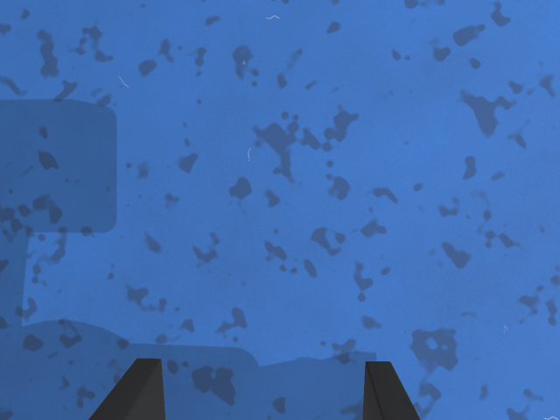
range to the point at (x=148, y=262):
143 millimeters
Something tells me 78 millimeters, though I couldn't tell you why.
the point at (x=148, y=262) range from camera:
143 millimeters
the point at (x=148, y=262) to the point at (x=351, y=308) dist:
74 millimeters
